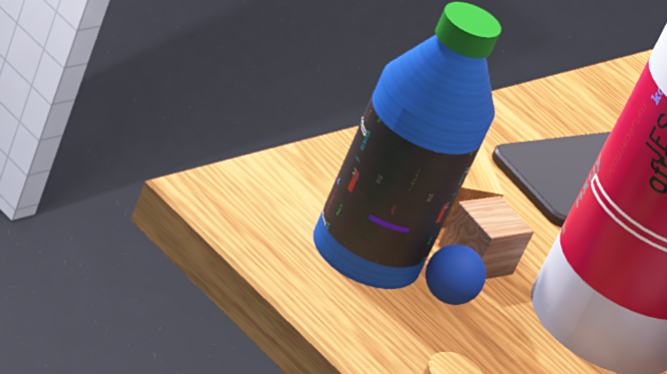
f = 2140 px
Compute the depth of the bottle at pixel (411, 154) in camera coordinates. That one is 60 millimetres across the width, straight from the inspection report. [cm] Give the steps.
Actual size ≈ 6.0 cm (your figure)
Edges: (363, 119), (469, 169)
Size in the image = √((469 - 363)² + (169 - 119)²) = 117 px
Depth = focal length · actual size / size in the image = 2140 · 6.0 / 117 = 109.7 cm
